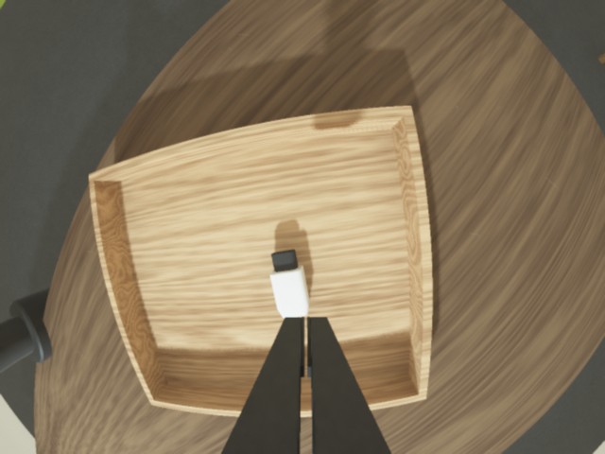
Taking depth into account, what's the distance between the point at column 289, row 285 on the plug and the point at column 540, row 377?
287 millimeters
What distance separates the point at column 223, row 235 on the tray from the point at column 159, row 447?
287 millimeters
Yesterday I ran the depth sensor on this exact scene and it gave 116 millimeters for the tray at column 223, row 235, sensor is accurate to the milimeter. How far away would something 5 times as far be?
580 millimeters
